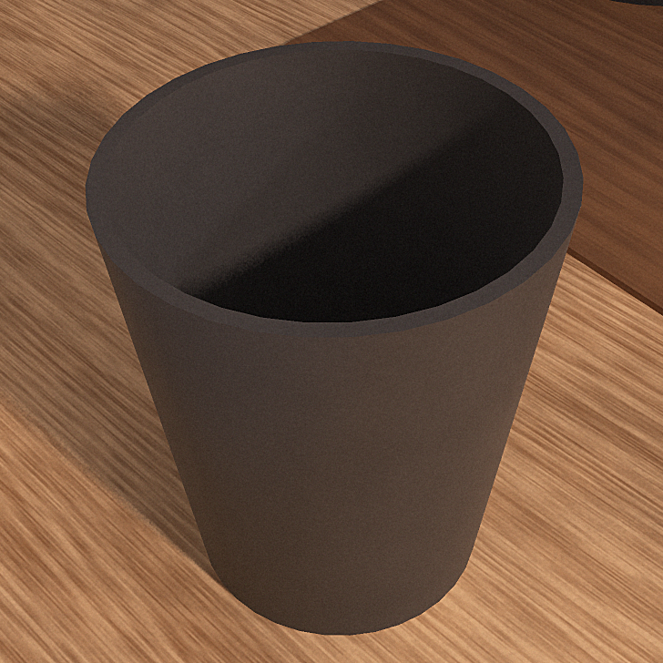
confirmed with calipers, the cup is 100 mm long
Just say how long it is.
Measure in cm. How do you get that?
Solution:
Physical span ≈ 10.0 cm (given)
So the length is 10.0 cm.
